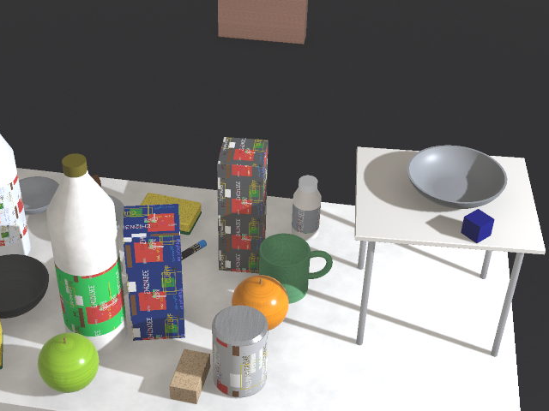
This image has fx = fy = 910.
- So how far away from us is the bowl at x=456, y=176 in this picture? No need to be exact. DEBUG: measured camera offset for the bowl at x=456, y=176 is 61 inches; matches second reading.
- That's 61 inches.
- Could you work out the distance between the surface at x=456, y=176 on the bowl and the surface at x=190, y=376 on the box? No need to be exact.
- It comes to 22 inches.
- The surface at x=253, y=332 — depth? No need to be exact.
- 57 inches.
